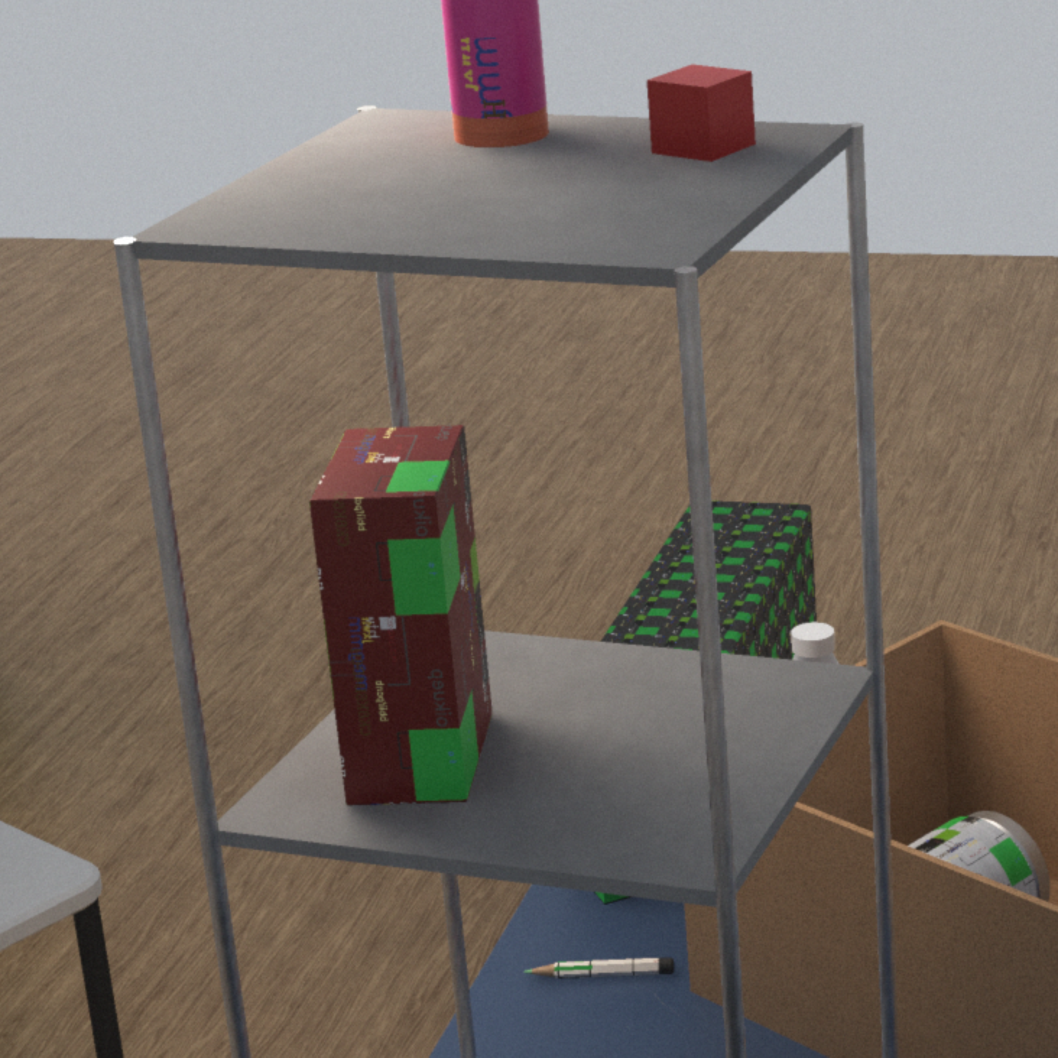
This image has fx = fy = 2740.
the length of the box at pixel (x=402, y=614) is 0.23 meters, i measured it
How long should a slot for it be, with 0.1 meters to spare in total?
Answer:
0.33 meters
